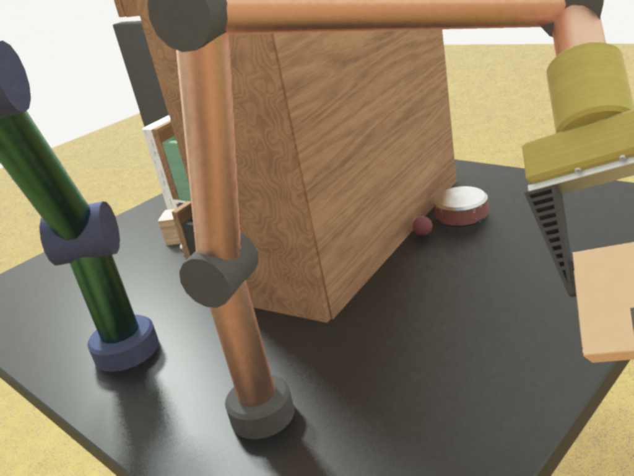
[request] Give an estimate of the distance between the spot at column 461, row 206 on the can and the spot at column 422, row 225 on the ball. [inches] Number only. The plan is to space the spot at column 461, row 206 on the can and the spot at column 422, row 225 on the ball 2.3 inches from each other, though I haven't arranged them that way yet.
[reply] 2.7
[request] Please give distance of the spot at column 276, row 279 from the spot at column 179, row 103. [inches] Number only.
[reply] 10.3
